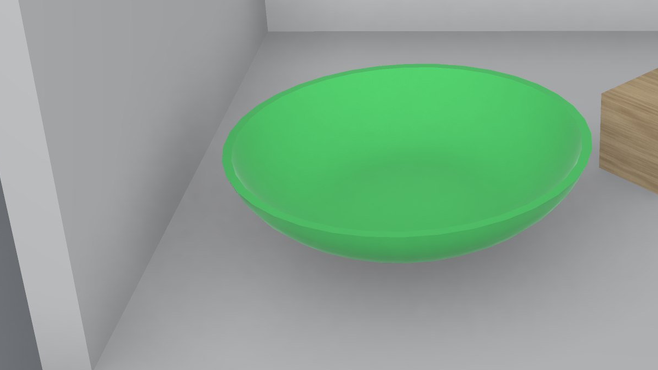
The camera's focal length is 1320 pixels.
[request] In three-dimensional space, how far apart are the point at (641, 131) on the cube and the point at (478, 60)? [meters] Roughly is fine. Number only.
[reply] 0.12
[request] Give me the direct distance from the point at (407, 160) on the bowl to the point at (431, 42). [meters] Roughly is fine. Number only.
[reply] 0.11
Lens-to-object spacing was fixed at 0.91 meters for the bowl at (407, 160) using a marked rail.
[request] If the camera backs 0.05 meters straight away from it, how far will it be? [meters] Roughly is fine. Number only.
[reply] 0.96
